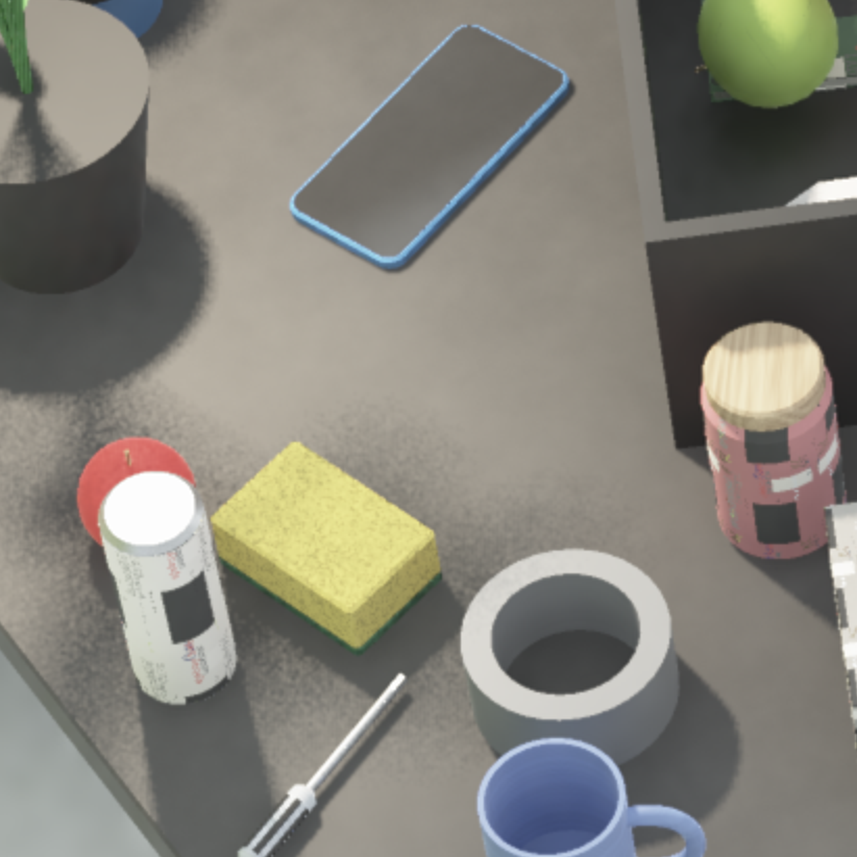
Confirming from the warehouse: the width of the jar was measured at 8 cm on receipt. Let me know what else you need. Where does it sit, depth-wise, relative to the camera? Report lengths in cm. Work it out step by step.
Real size ≈ 8.0 cm, as given
Edge pixels: (710, 449), (836, 431)
Size in pixels = √((836 - 710)² + (449 - 431)²) = 127 px
Focal length ≈ 7970 px
Distance from the camera = focal length × real size / size in pixels = 7970 × 8.0 / 127 = 502.0 cm
